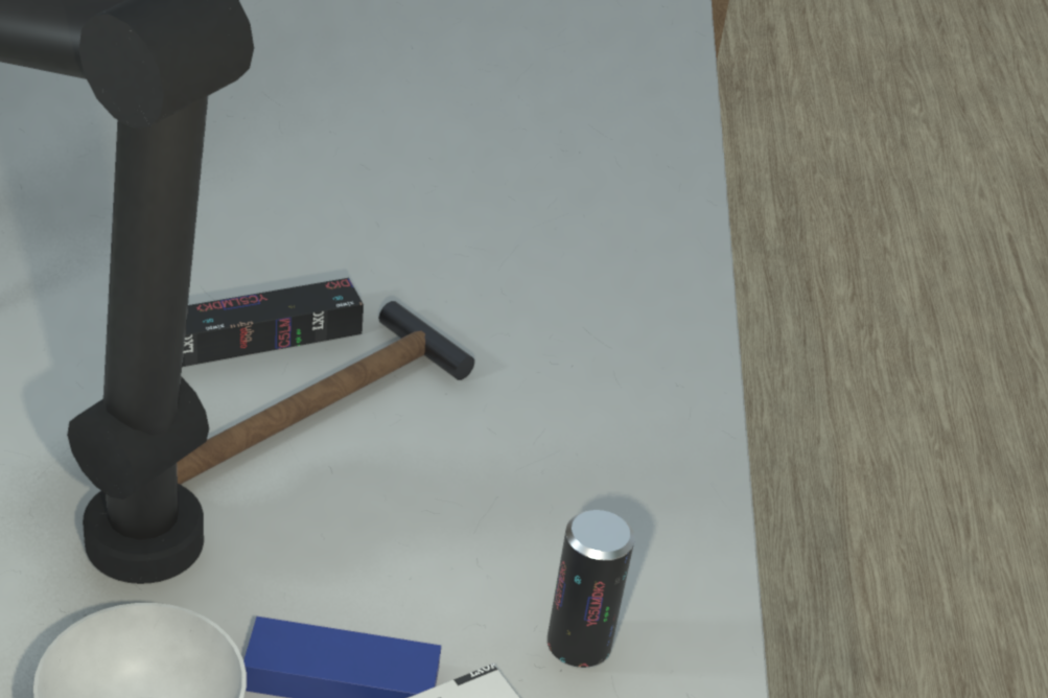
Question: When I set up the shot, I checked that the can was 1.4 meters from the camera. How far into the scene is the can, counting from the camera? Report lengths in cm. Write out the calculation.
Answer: Depth = 140.0 cm (from the question)
There's nothing to calculate: the depth is 140.0 cm.
